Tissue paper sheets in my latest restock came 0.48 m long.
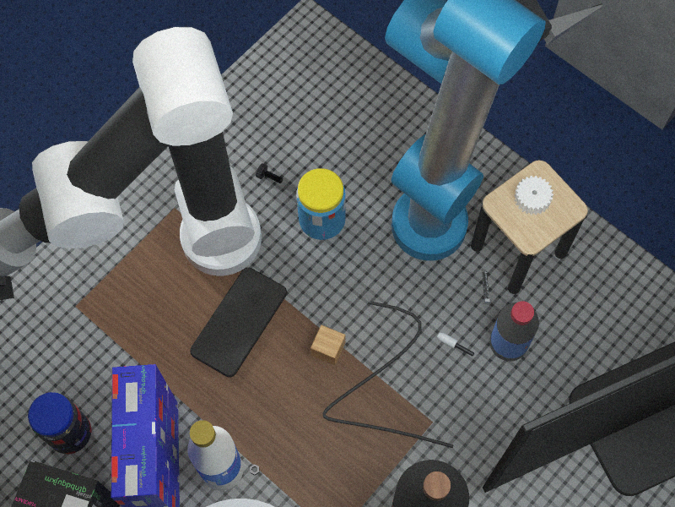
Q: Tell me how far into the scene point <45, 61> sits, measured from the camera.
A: 2.87 m
